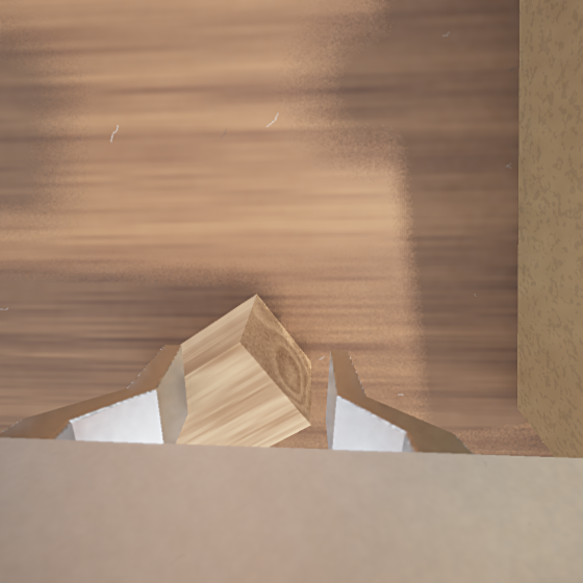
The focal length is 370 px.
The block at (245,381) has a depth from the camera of 0.1 metres.
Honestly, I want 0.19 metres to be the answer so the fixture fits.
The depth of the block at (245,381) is 0.1 metres.
